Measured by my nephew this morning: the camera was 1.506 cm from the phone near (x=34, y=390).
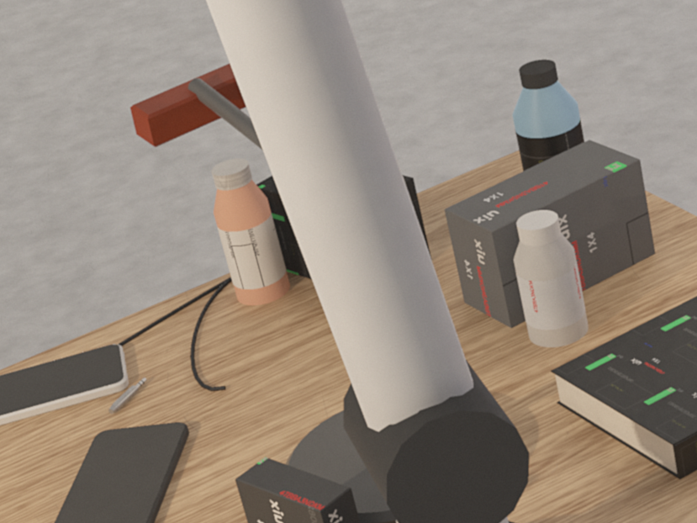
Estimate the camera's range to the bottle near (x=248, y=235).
around 1.542m
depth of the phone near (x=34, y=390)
It looks closer to 1.506m, so I'd double-check that 1.506 cm.
